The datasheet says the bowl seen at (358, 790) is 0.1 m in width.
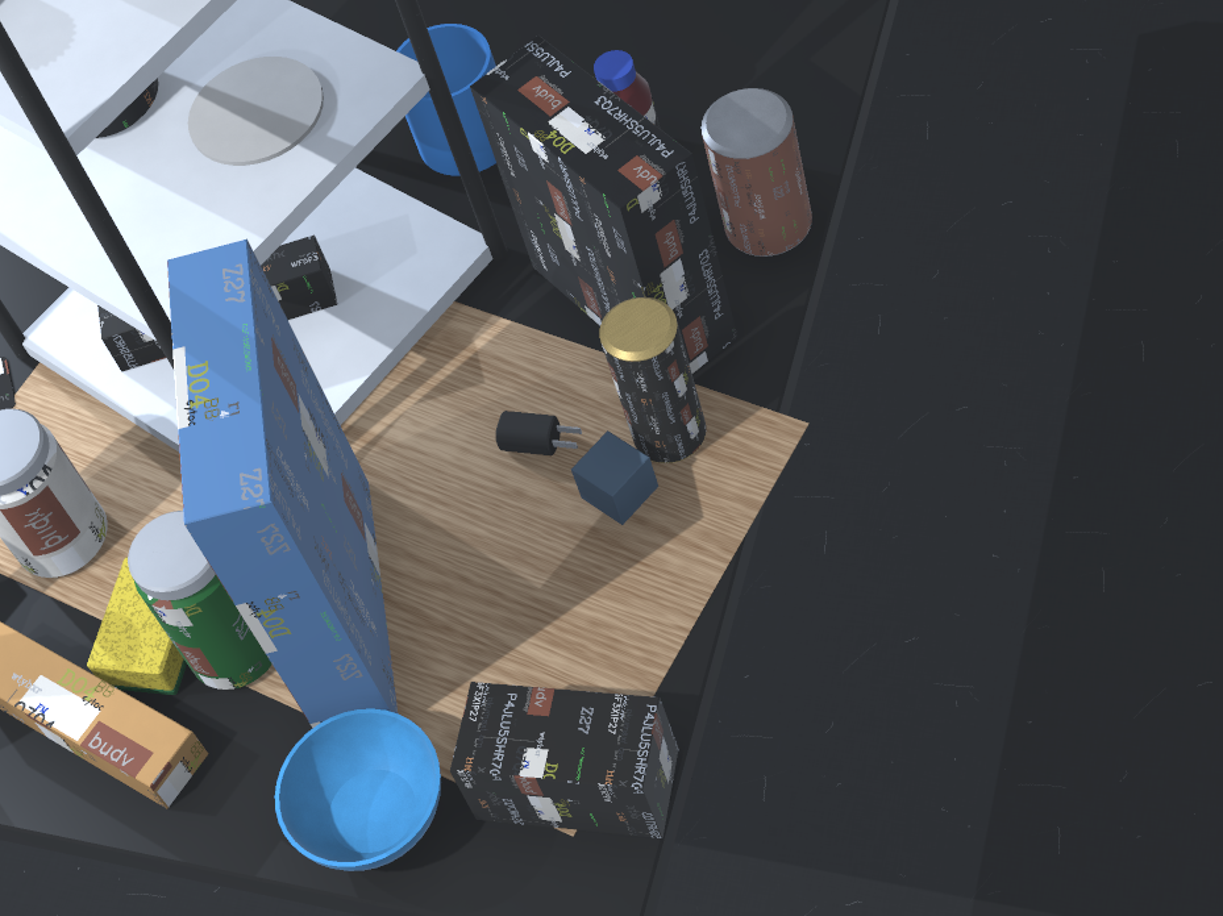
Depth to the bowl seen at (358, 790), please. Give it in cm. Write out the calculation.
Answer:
True size = 10.0 cm (your figure)
Edges: (275, 790), (440, 790)
Apparent size = 440 - 275 = 165 px
Focal length ~ 2320 px
Depth = focal length * true size / apparent size = 2320 * 10.0 / 165 = 140.6 cm
